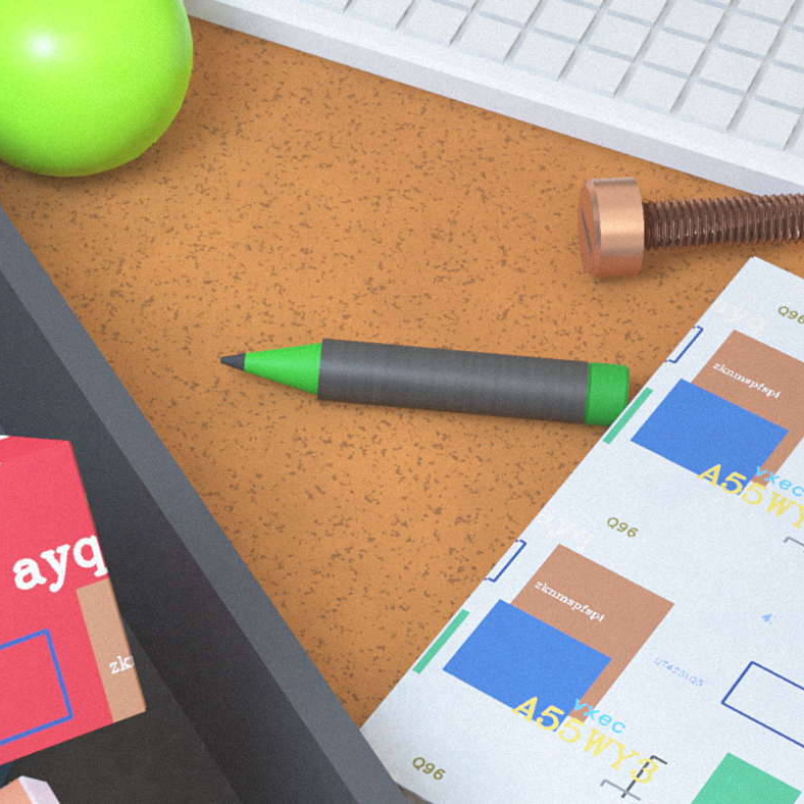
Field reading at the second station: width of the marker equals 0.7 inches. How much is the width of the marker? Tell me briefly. 0.7 inches wide.
